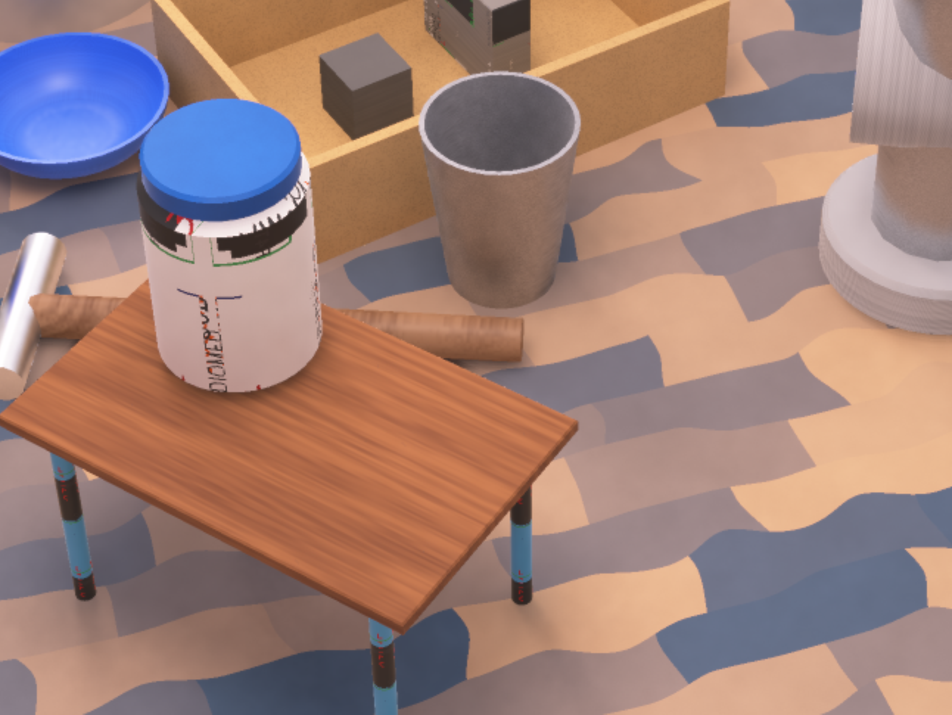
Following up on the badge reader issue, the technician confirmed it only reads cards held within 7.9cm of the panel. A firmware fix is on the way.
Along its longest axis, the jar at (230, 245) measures 14.3cm.
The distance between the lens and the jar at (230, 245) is 118.2cm.
